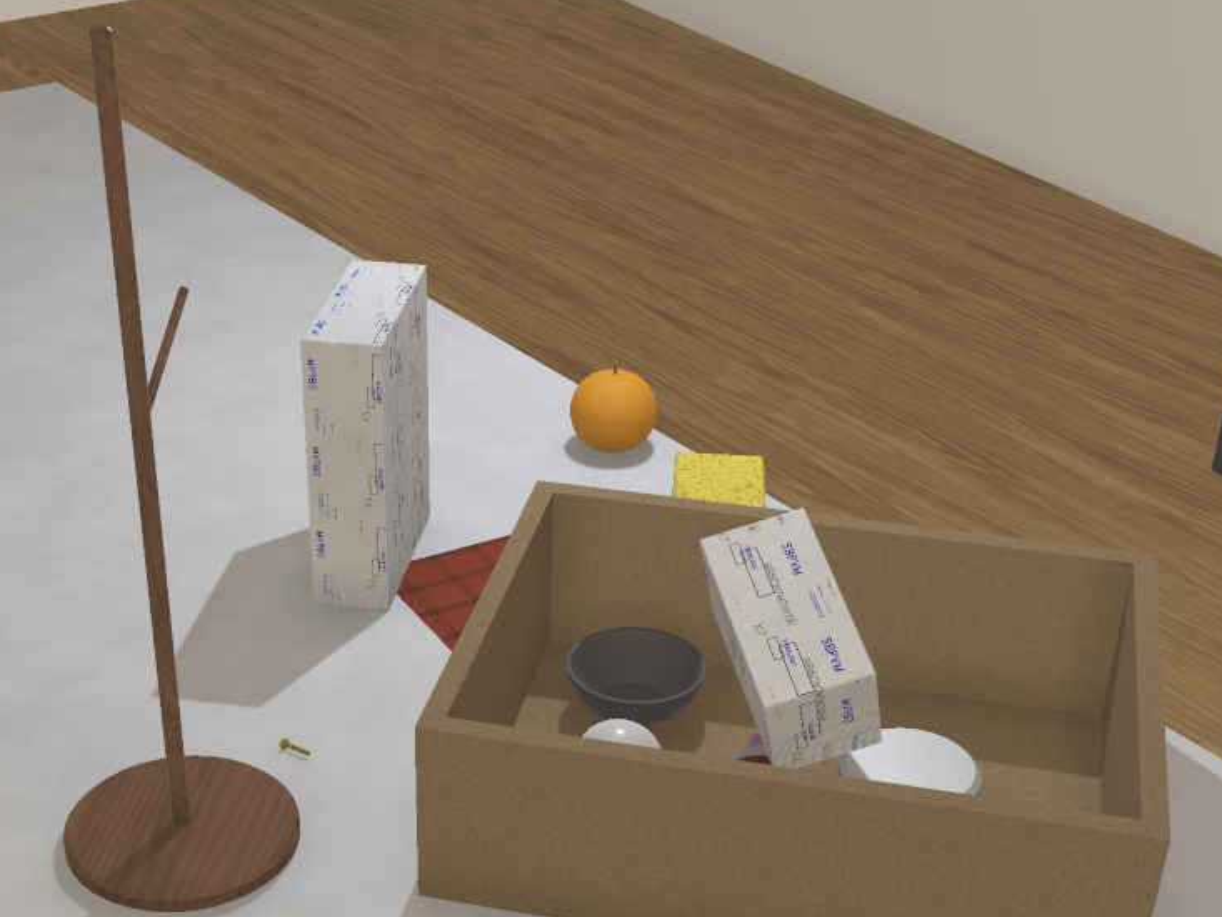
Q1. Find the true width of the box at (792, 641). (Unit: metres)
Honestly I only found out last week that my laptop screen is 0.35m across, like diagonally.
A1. About 0.073m

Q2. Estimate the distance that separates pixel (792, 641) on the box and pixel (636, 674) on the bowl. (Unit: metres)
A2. About 0.214m

